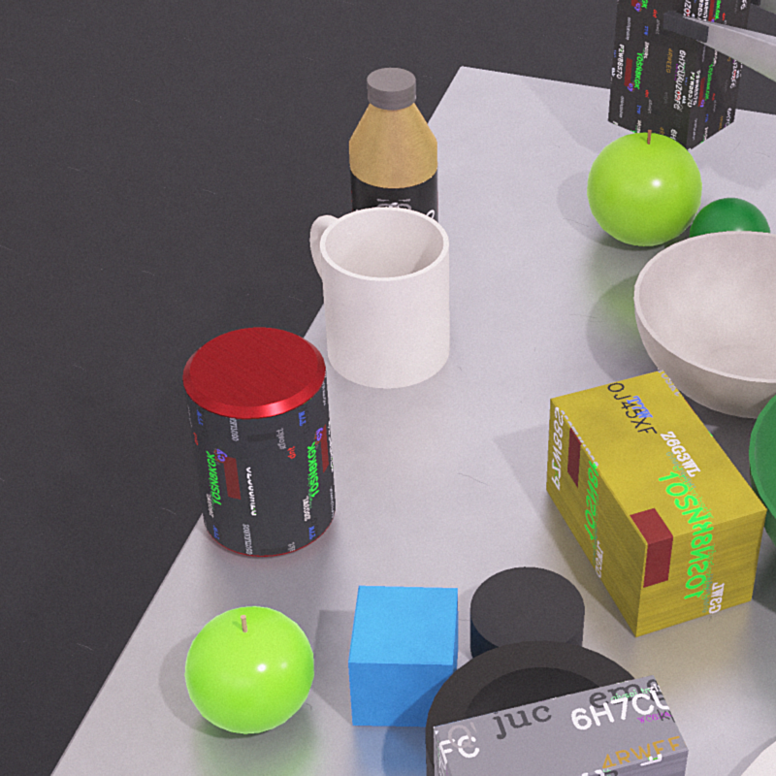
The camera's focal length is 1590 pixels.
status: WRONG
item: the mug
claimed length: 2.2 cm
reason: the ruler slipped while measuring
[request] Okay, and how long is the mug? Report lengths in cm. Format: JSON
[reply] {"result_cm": 11.4}
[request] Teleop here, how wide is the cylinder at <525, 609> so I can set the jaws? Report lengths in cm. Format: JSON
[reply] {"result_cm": 5.9}
